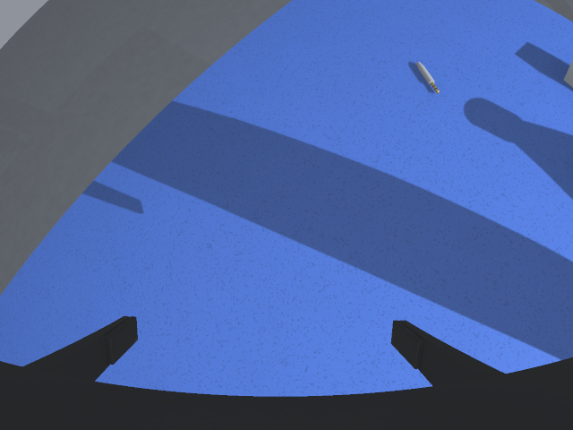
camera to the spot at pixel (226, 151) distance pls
36.1 cm
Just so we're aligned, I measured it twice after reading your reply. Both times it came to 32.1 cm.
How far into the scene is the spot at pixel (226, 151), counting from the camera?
32.1 cm
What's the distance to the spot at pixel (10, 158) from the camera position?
166.7 cm
